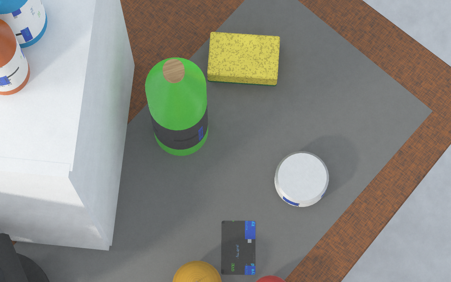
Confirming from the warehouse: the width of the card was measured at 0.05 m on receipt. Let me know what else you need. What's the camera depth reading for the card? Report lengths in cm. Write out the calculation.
Real size = 5.0 cm (as stated)
Endpoints: (221, 247), (255, 247)
Size in the image = 255 - 221 = 34 px
Focal length ≈ 1190 px
Distance from the camera = focal length * real size / size in the image = 1190 * 5.0 / 34 = 175.0 cm
